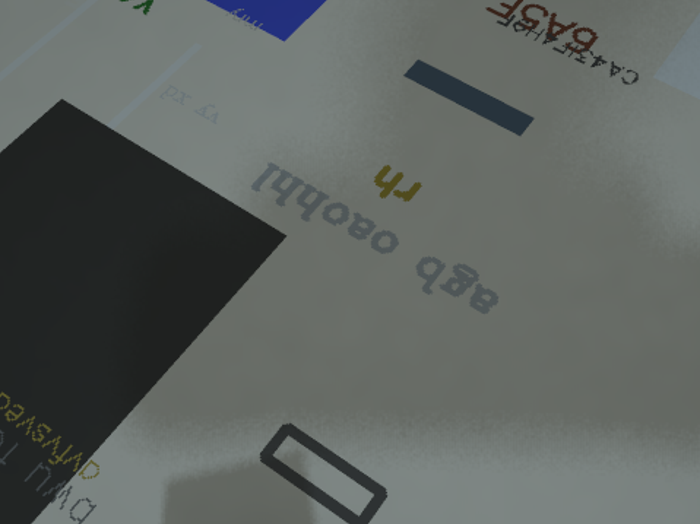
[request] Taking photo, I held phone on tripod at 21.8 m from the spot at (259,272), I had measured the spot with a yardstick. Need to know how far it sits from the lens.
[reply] About 21.8 cm, going by the photo. Is 21.8 m a typo?
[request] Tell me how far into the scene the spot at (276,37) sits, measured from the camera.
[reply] 26.1 cm
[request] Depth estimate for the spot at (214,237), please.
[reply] 22.4 cm
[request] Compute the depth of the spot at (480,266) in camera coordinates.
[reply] 21.6 cm
